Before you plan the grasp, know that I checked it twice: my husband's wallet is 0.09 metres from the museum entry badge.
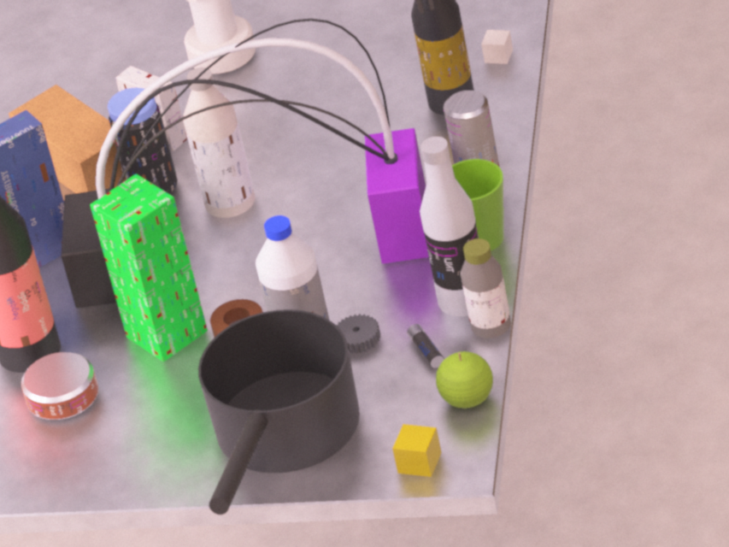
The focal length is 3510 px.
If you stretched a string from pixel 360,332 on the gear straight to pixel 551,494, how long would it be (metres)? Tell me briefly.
The direct distance between pixel 360,332 on the gear and pixel 551,494 works out to 0.81 metres.
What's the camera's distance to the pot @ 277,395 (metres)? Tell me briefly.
The distance between the lens and the pot @ 277,395 is 3.99 metres.
